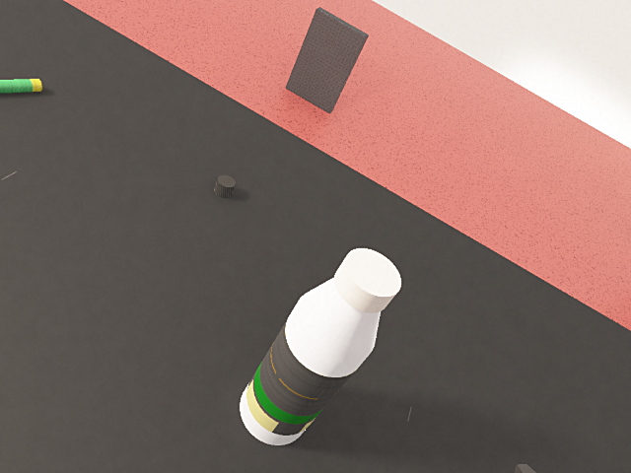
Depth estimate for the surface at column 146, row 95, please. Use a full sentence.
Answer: Relative to the camera, the surface at column 146, row 95 sits at a depth of 525 millimetres.
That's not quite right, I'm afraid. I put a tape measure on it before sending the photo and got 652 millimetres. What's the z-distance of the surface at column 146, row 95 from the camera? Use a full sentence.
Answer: The distance from the camera to the surface at column 146, row 95 is 652 millimetres.
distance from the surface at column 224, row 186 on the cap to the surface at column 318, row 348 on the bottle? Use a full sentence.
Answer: The vector from the surface at column 224, row 186 on the cap to the surface at column 318, row 348 on the bottle has a length of 299 millimetres.
